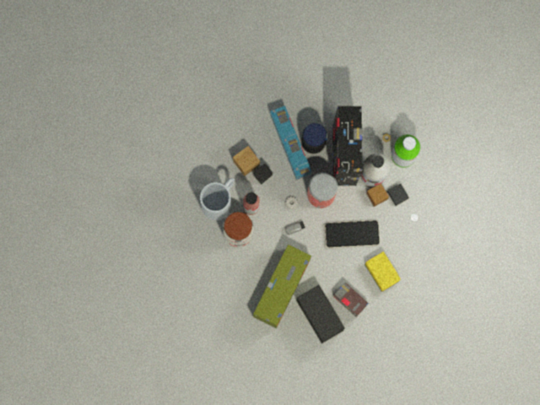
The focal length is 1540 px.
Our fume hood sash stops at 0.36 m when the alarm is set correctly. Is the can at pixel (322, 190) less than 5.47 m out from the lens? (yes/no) yes
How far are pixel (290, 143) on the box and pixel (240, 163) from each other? 0.14 m
